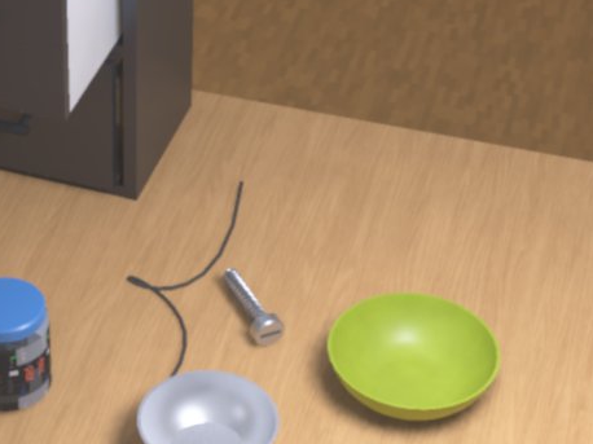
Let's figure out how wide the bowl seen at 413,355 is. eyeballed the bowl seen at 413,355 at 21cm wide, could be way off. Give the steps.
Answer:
Depth ~ 180.9 cm
Edges: (330, 356), (499, 356)
Size in the image = 499 - 330 = 169 px
Focal length ~ 2040 px
Physical size = depth * size in the image / focal length = 180.9 * 169 / 2040 = 15.0 cm
